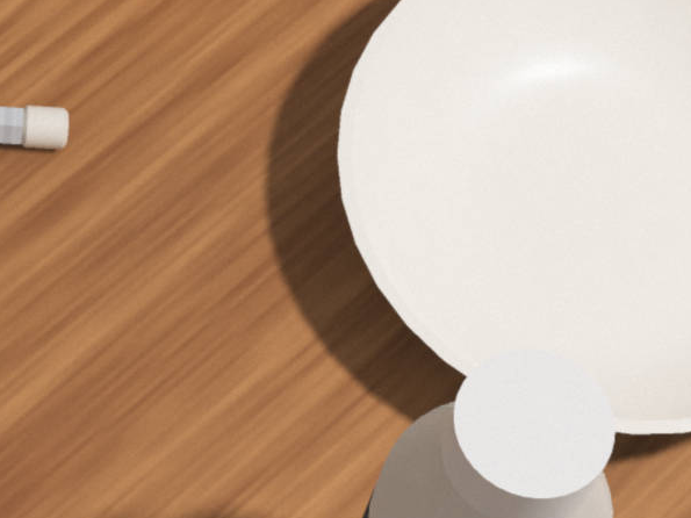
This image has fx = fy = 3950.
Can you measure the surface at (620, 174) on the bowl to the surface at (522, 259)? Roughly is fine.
approximately 0.03 meters

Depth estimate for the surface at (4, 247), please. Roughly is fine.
approximately 0.86 meters

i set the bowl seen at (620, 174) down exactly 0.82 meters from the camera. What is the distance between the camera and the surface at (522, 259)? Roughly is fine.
approximately 0.81 meters

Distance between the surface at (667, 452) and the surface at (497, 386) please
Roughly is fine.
approximately 0.13 meters

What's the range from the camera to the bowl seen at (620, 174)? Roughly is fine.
0.82 meters

